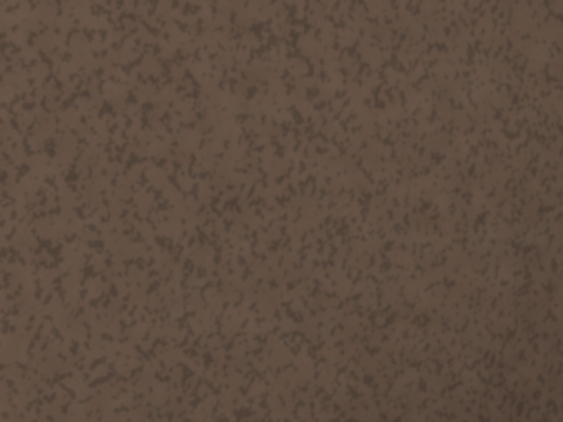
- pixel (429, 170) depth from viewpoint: 0.259 m
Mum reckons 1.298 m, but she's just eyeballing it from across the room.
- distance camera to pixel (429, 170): 0.259 m
